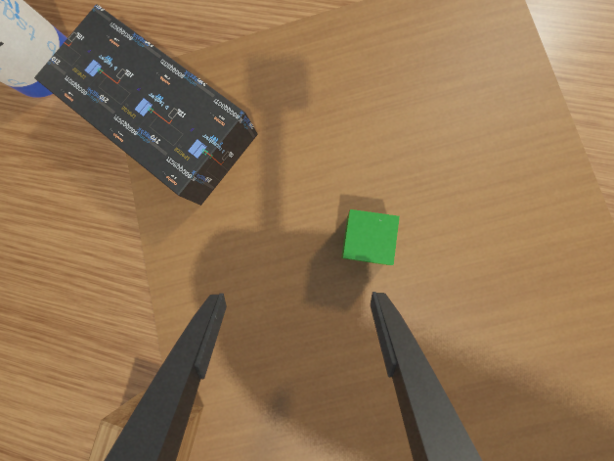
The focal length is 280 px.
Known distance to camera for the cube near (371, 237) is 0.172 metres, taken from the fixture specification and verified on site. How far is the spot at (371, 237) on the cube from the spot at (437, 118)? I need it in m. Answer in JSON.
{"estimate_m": 0.112}

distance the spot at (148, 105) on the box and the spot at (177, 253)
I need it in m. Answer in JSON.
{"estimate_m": 0.106}

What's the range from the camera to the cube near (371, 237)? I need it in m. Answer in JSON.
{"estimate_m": 0.172}

